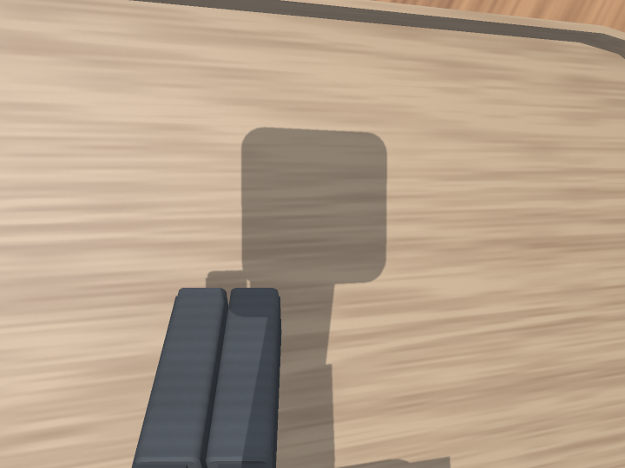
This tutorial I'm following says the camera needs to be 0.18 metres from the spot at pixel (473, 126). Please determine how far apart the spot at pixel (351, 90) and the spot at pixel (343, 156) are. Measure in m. 0.019 meters
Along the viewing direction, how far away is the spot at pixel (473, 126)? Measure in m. 0.159 meters
